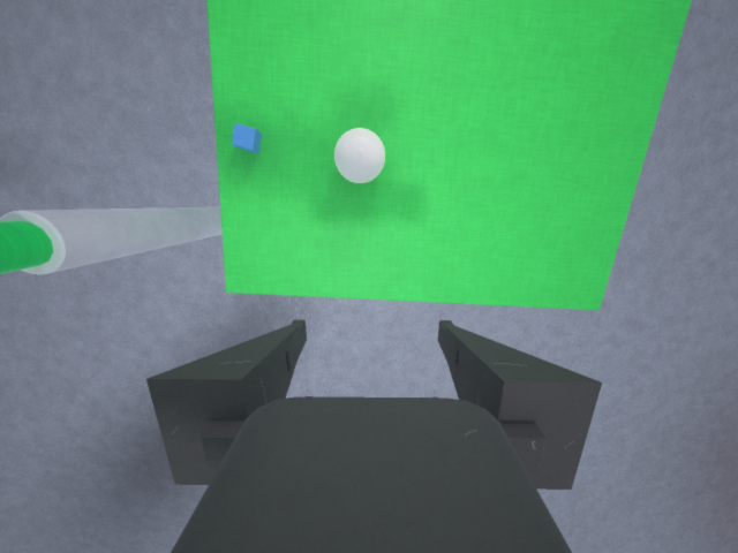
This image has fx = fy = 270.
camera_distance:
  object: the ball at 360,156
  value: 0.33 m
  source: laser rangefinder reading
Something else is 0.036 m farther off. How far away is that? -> 0.366 m
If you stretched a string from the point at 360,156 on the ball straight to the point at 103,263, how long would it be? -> 1.436 m
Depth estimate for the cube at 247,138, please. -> 0.355 m
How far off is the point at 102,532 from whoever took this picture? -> 1.574 m
